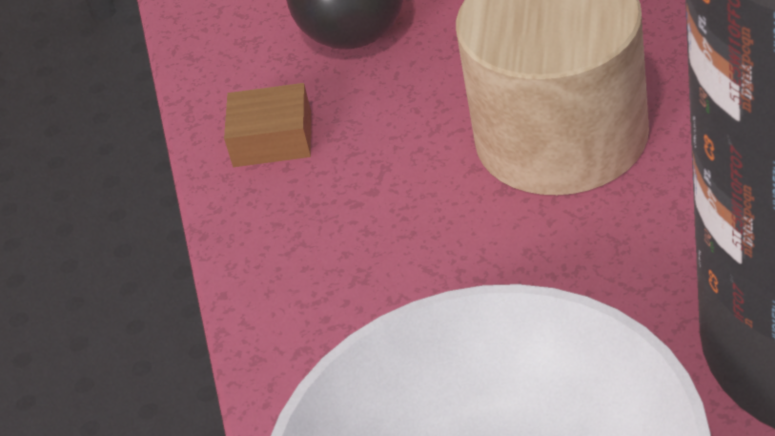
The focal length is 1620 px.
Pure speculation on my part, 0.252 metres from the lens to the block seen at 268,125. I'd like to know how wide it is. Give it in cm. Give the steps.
Distance: about 55.3 cm
Endpoints: (225, 130), (311, 119)
Size in pixels = sqrt((311 - 225)^2 + (130 - 119)^2) = 87 px
Real size = distance * size in pixels / focal length = 55.3 * 87 / 1620 = 3.0 cm
